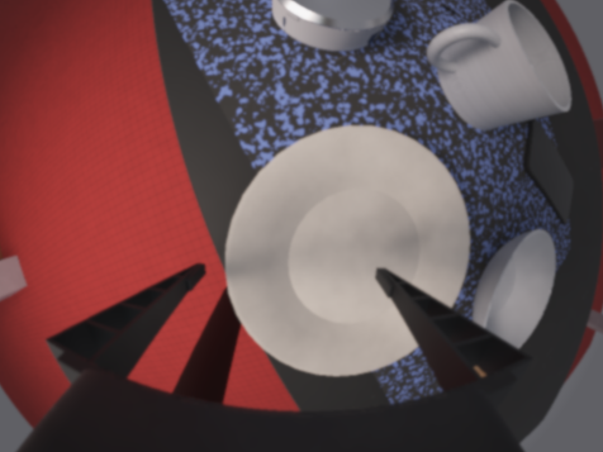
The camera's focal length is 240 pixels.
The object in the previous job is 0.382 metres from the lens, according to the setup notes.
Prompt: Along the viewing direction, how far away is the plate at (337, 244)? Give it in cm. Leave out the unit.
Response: 15.2

